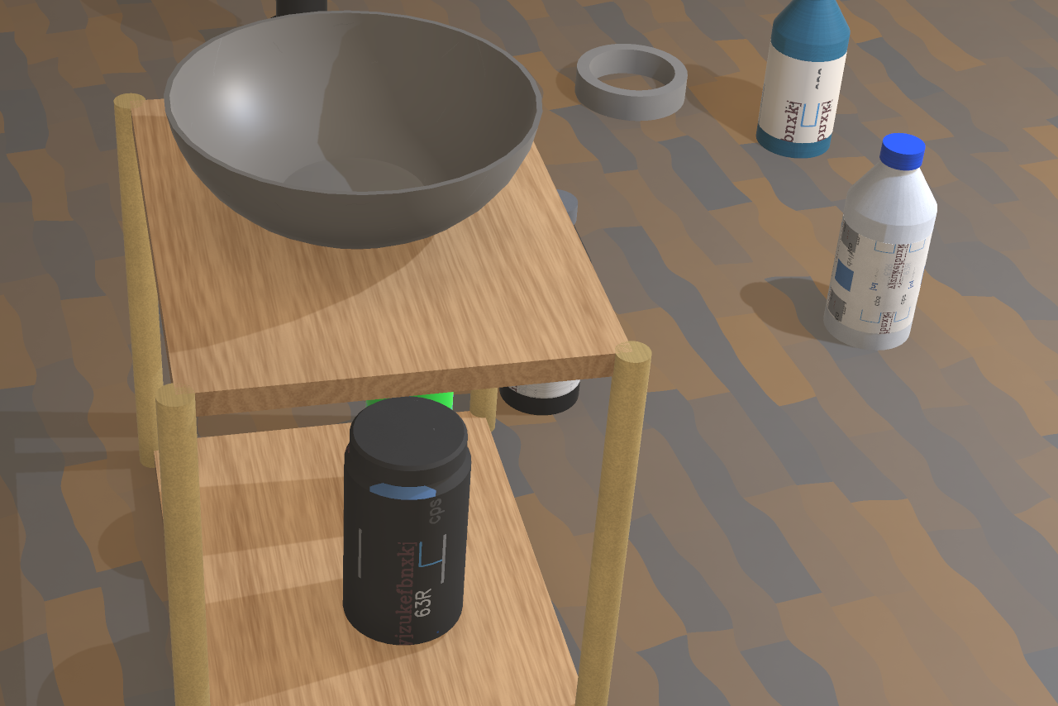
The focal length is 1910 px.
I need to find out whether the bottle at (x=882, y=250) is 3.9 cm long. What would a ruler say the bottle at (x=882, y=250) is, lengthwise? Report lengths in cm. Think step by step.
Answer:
Distance: about 137.7 cm
Endpoints: (860, 348), (906, 134)
Size in pixels = sqrt((906 - 860)^2 + (348 - 134)^2) = 219 px
True size = distance * size in pixels / focal length = 137.7 * 219 / 1910 = 15.8 cm
